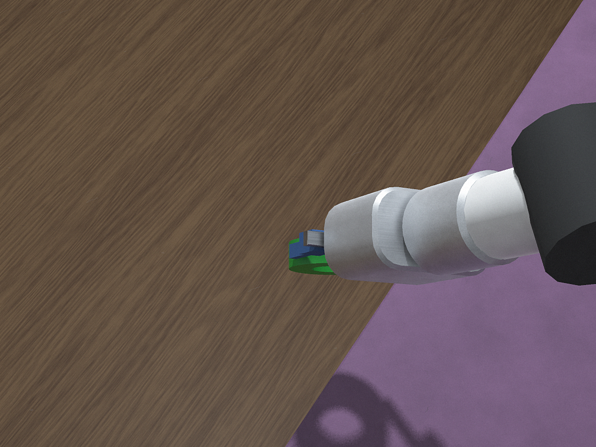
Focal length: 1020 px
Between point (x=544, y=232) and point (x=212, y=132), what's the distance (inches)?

61.3 in

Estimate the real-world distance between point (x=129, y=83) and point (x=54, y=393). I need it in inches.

27.4 in

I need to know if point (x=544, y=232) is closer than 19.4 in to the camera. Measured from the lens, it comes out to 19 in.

yep

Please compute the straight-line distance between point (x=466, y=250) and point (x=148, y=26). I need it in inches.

65.3 in

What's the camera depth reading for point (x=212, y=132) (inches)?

76.7 in

